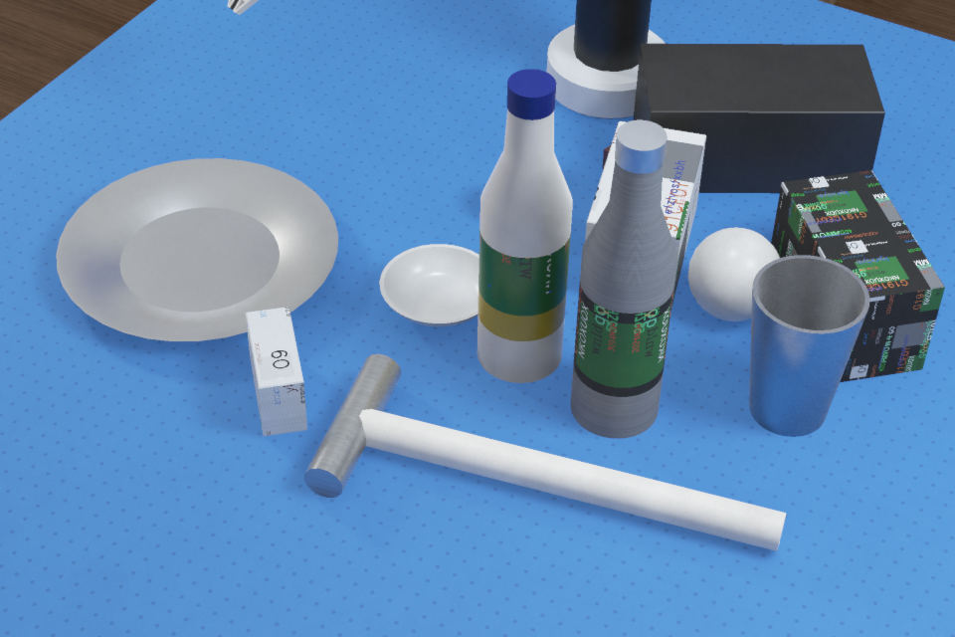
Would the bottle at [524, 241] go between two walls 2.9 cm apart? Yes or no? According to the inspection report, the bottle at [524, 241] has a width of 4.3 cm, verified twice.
no
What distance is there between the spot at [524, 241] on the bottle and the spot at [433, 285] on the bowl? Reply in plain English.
I get 12.4 cm.
